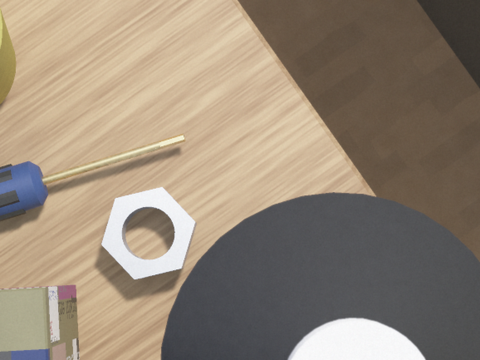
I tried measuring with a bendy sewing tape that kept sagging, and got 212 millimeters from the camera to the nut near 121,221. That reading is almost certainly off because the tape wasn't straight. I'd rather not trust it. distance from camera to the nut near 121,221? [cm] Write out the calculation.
True size ≈ 3.7 cm
Endpoints: (102, 244), (195, 222)
Apparent size = sqrt((195 - 102)^2 + (244 - 222)^2) = 96 px
Focal length ≈ 1560 px
Distance from the camera = focal length * true size / apparent size = 1560 * 3.7 / 96 = 60.1 cm
